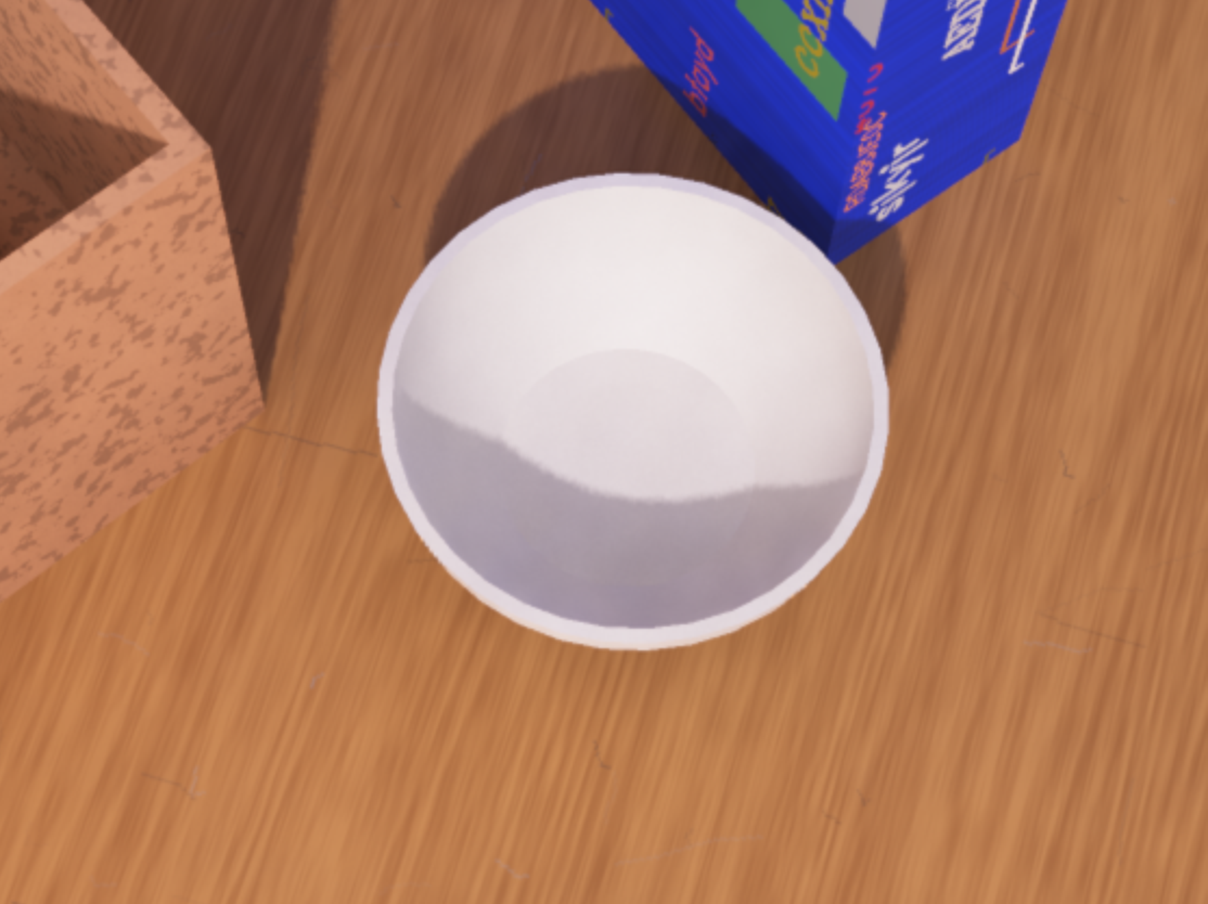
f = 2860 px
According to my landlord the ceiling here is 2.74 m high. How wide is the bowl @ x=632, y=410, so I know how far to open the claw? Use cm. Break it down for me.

Depth ≈ 58.3 cm
Opposite edges: (458, 235), (806, 583)
Apparent size = √((806 − 458)² + (583 − 235)²) = 492 px
True size = depth × apparent size ÷ focal length = 58.3 × 492 ÷ 2860 = 10.0 cm
